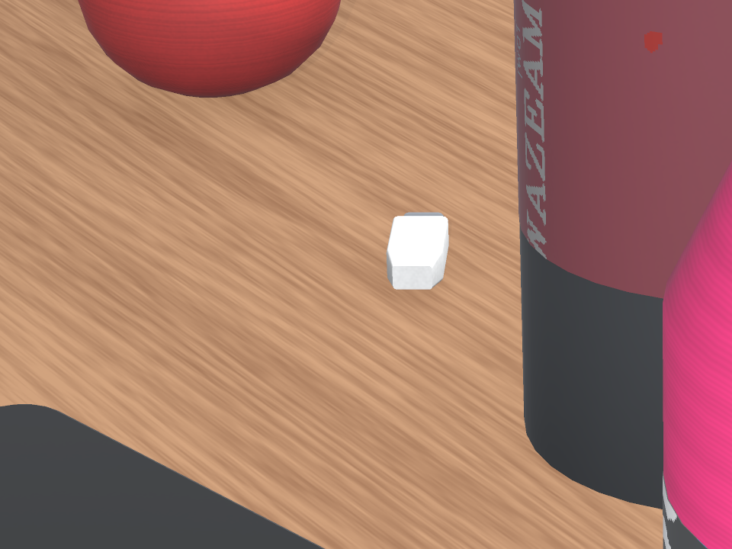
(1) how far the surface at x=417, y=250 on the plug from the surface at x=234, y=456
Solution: approx. 3.1 in
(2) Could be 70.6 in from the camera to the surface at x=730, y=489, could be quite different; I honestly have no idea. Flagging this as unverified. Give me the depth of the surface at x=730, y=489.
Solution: approx. 14.4 in
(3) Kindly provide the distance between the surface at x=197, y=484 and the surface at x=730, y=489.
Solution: approx. 10.7 in
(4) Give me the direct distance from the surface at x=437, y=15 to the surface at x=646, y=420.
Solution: approx. 9.8 in
